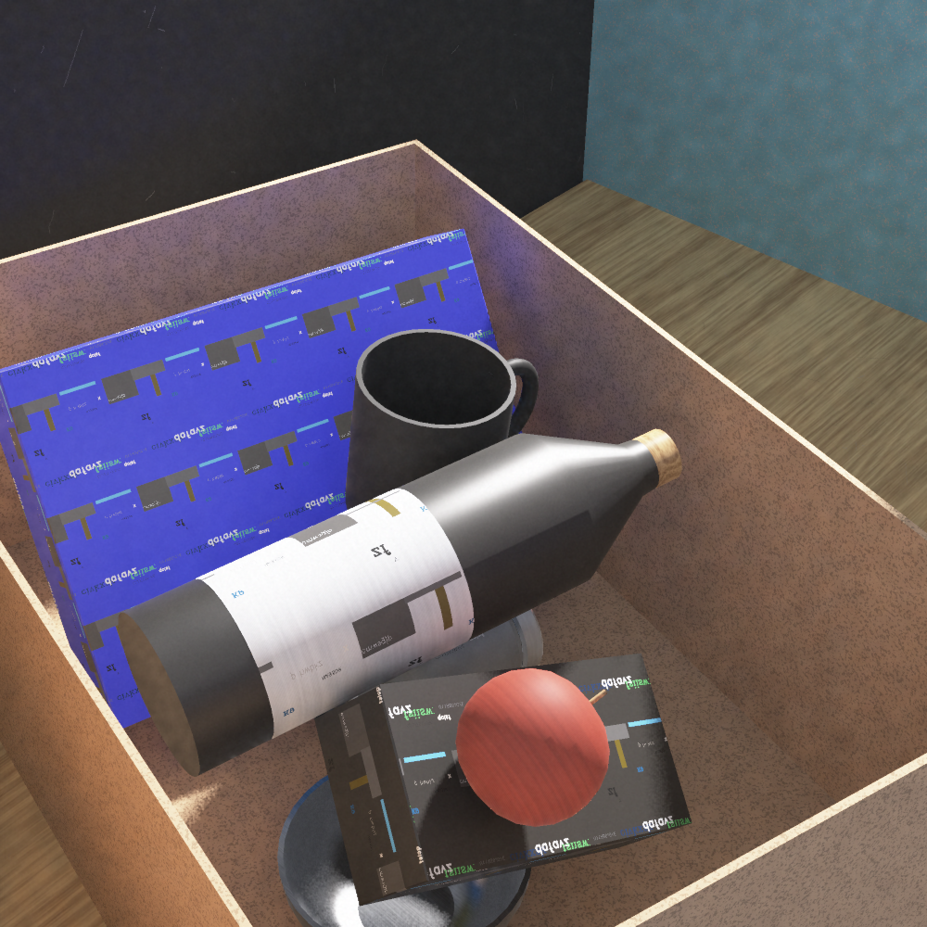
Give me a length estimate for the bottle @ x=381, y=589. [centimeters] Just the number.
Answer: 32
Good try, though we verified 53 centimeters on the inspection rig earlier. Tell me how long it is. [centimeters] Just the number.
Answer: 53
